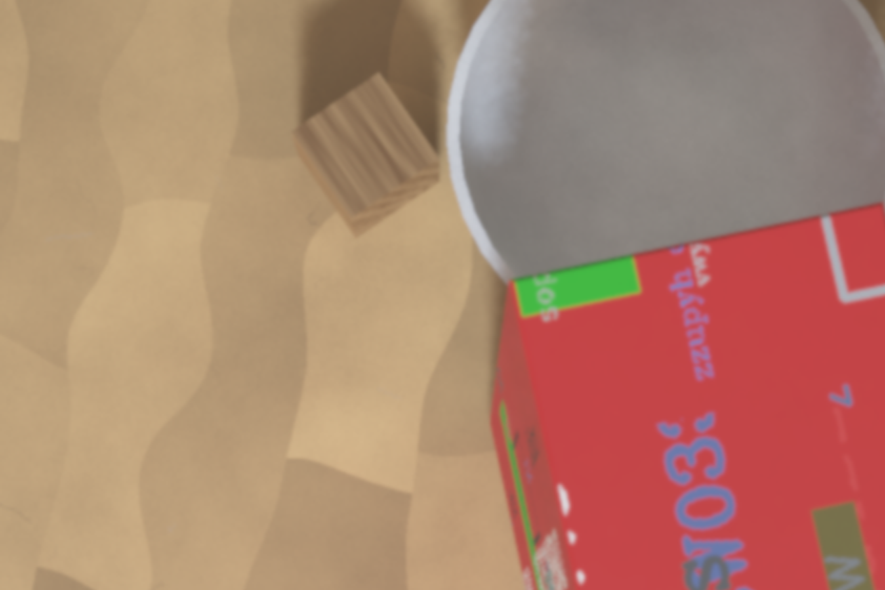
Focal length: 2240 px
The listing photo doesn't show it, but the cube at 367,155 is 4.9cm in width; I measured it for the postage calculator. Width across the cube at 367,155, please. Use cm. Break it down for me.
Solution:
Actual span = 4.9 cm (from the question)
So the width is 4.9 cm.
